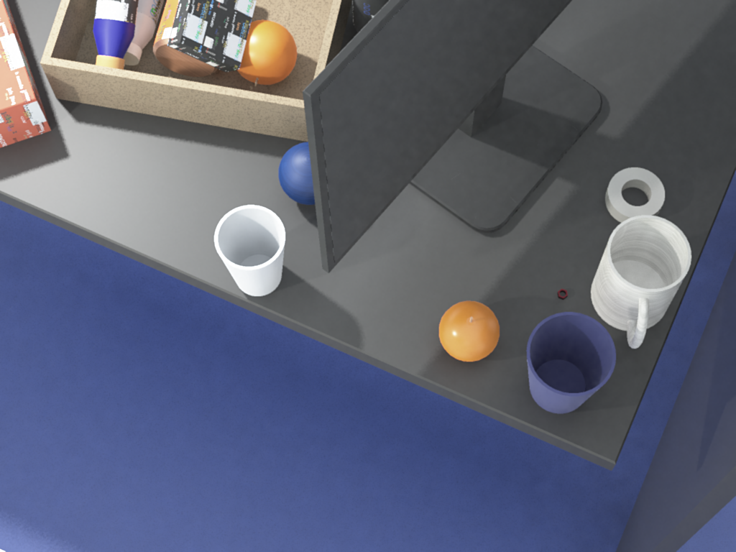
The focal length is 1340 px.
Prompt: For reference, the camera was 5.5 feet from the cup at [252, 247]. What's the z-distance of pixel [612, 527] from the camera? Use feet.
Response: Depth: 7.9 feet.

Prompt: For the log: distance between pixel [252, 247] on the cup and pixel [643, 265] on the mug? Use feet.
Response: 1.6 feet

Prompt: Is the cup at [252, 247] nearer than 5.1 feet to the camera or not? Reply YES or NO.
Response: NO.

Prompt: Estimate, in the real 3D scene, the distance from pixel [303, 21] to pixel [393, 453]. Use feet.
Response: 3.1 feet

